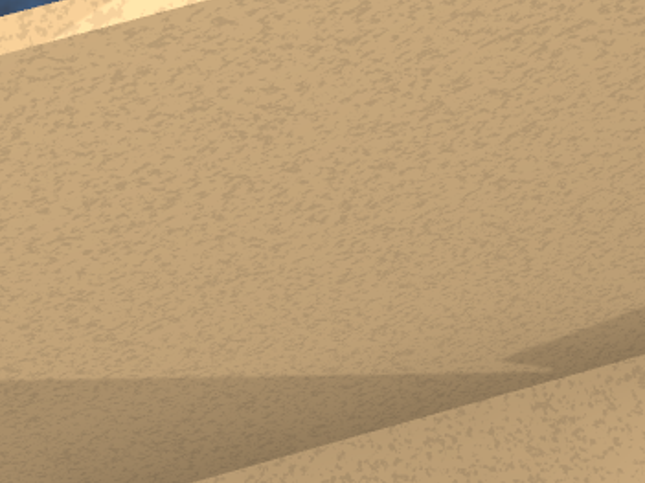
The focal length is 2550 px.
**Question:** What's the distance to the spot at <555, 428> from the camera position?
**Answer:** Roughly 50.2 cm.

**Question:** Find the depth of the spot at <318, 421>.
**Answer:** Roughly 48.2 cm.

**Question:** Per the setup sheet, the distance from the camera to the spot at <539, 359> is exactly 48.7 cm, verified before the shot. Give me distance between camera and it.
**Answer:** 48.7 cm.

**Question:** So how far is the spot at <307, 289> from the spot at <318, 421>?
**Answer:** Roughly 8.2 cm.

